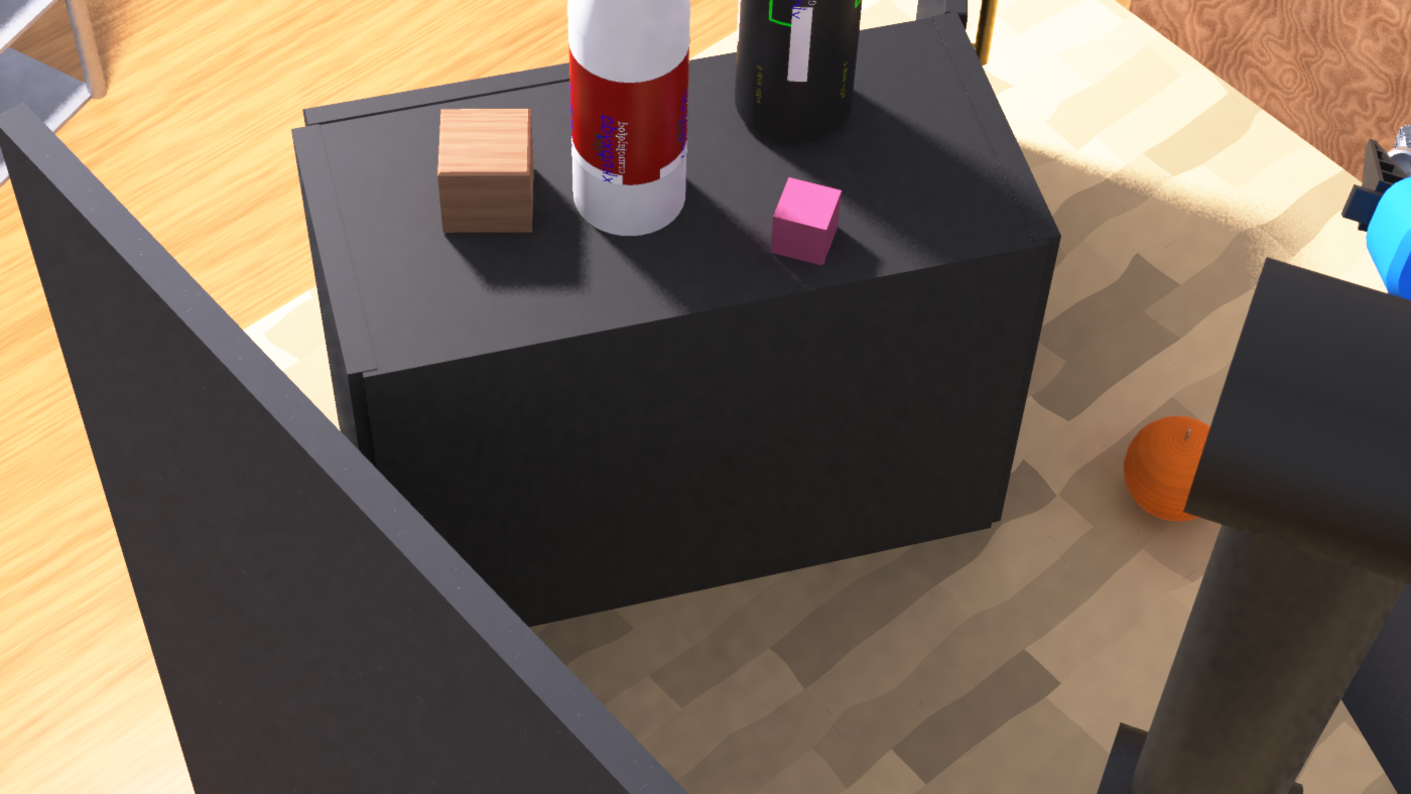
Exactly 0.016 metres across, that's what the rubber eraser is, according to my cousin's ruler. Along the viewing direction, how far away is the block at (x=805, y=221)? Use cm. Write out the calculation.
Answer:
Actual size ≈ 3.3 cm
Endpoints: (774, 213), (835, 229)
Size in the image = sqrt((835 - 774)^2 + (229 - 213)^2) = 63 px
Focal length ≈ 2460 px
Depth = focal length * actual size / size in the image = 2460 * 3.3 / 63 = 128.9 cm
